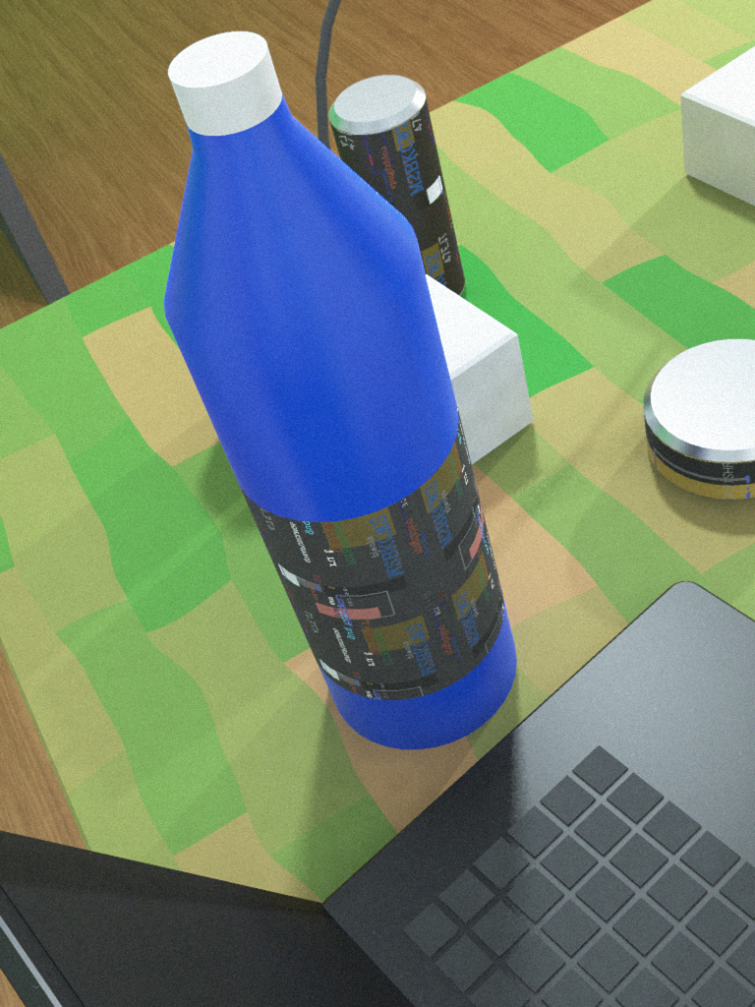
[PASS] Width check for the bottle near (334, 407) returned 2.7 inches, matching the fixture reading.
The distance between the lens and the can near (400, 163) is 22 inches.
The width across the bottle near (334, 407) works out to 2.7 inches.
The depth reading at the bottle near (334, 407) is 13.4 inches.
